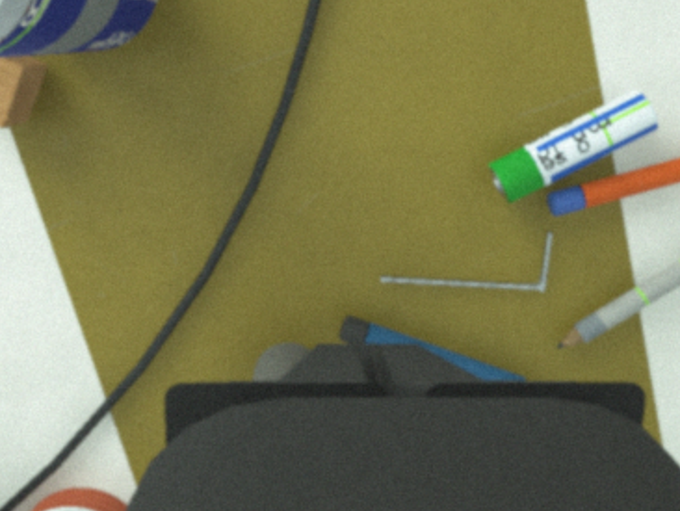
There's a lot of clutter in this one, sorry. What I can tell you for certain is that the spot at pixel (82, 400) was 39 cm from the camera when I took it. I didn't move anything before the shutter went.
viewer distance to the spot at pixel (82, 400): 39 cm
